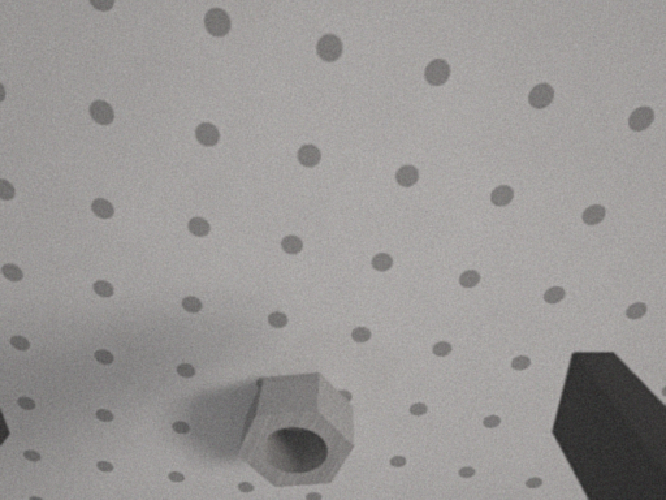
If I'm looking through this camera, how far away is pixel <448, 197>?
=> Looks like 13 centimetres.
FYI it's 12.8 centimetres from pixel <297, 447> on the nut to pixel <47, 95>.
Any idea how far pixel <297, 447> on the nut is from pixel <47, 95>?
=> I get 12.8 centimetres.
